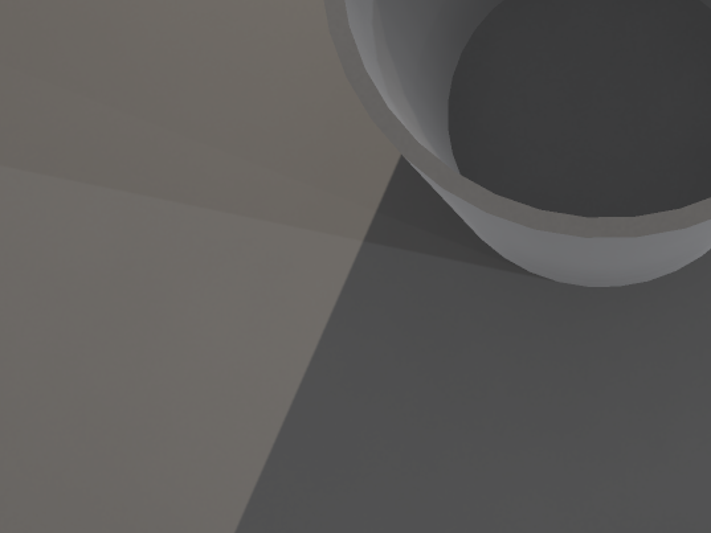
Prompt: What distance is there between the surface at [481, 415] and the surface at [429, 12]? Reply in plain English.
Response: Taking depth into account, the surface at [481, 415] and the surface at [429, 12] are 2.8 in apart.

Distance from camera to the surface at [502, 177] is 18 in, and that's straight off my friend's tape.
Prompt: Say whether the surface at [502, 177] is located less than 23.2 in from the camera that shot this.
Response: Yes

